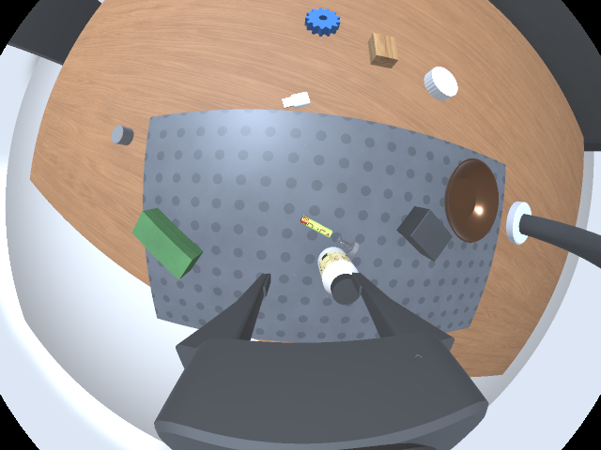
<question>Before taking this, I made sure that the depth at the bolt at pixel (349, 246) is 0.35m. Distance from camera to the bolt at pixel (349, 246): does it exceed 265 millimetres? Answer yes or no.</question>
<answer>yes</answer>
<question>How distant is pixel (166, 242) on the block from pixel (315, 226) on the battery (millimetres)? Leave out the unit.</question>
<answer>253</answer>
